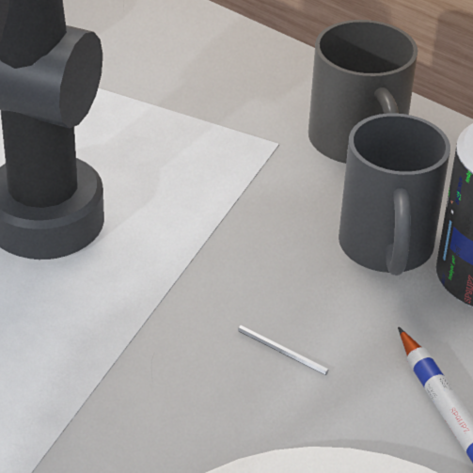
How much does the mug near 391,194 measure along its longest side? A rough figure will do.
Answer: ~11 centimetres
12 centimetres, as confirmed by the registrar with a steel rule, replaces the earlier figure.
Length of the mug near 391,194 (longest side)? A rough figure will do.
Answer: 12 centimetres
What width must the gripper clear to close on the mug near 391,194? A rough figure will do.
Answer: ~7 centimetres
